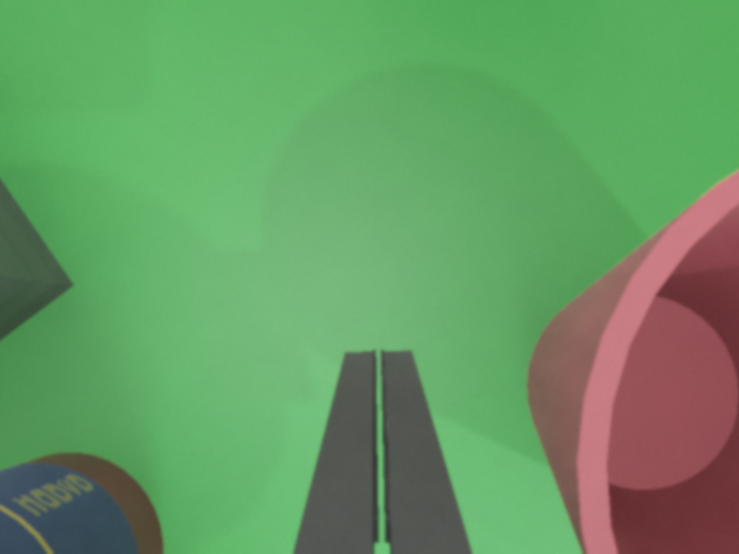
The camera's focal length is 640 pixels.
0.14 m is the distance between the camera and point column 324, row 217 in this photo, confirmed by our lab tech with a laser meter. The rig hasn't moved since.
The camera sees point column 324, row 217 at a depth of 0.14 m.
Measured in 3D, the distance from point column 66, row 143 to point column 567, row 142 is 0.11 m.
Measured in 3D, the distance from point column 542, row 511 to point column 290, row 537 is 0.05 m.
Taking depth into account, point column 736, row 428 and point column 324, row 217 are 0.09 m apart.
